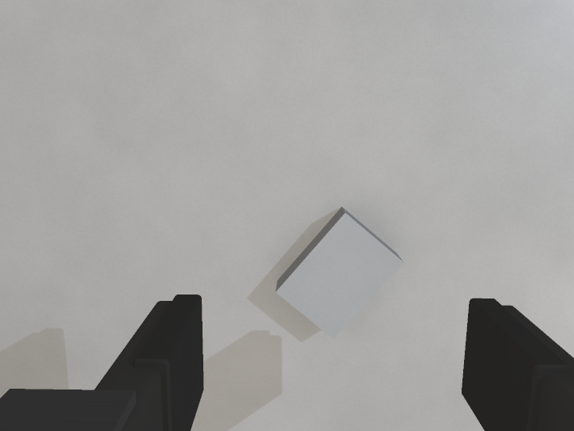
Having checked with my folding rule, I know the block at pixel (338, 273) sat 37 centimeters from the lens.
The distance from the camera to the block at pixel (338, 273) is 37 centimeters.
